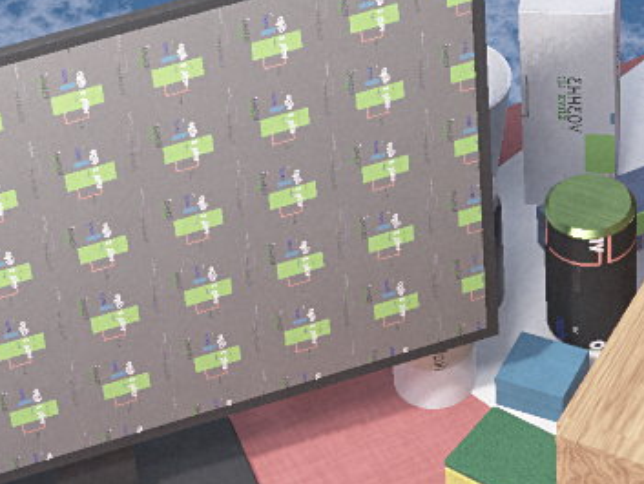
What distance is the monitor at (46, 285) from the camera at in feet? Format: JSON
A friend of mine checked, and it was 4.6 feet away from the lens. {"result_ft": 4.6}
